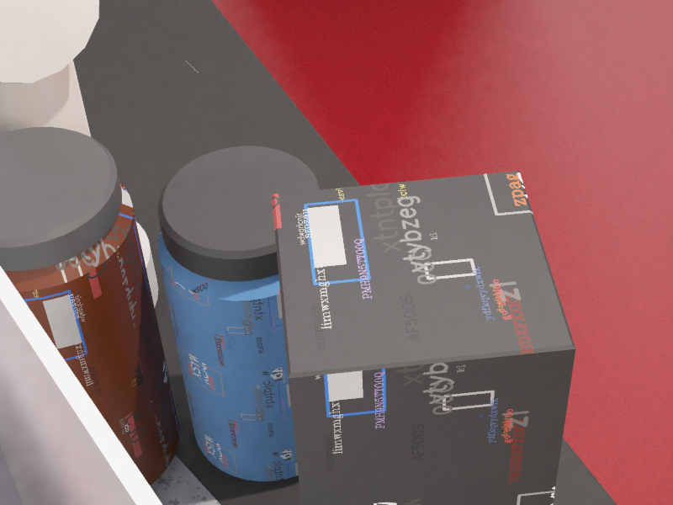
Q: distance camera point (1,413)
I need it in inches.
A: 16
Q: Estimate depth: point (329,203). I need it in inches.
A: 13.5
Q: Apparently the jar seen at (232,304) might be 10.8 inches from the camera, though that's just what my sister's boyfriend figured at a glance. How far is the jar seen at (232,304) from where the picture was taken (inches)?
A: 16.9
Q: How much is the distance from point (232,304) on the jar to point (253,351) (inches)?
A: 1
